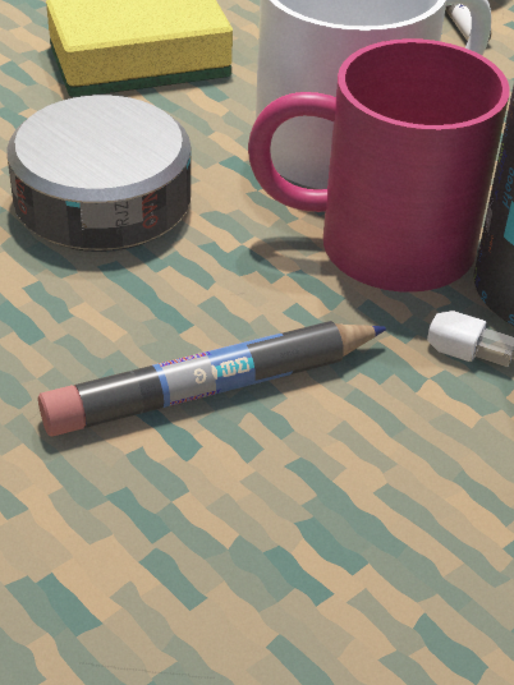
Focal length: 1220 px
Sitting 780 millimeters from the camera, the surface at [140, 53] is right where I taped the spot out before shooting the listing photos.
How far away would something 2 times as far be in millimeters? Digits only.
1560

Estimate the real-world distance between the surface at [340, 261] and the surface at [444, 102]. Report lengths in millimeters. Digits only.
101

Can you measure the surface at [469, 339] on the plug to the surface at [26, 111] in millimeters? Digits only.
334

